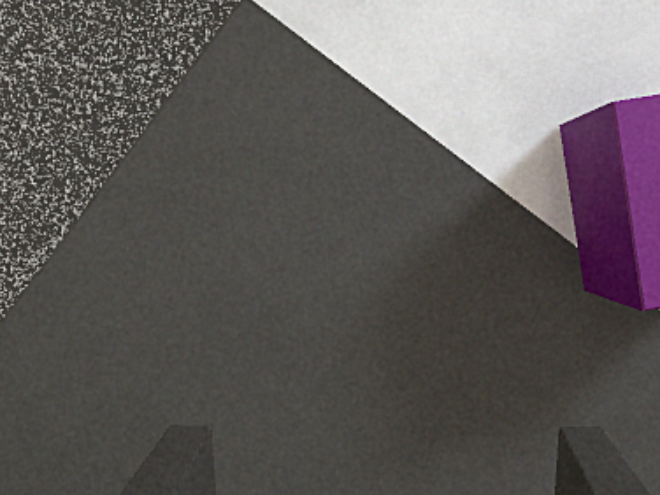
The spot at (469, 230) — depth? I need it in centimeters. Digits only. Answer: 29.6
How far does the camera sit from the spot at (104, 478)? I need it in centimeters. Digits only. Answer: 31.1
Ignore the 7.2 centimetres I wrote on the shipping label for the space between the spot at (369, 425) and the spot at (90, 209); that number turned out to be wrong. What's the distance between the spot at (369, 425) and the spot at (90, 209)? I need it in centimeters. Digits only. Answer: 15.8
